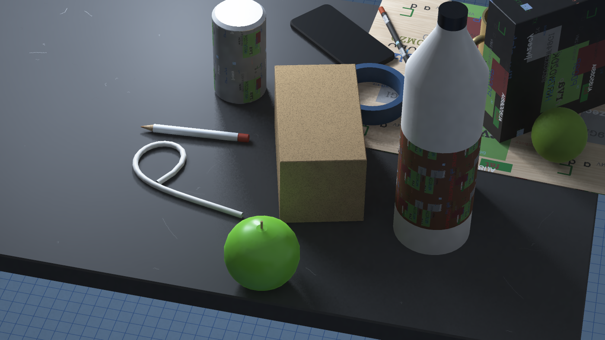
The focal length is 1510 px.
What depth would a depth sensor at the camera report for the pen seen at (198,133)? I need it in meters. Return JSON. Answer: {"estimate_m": 1.84}
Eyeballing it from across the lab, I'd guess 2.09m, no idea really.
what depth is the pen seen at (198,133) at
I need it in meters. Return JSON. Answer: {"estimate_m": 1.84}
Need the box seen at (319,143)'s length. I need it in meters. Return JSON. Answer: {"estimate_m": 0.19}
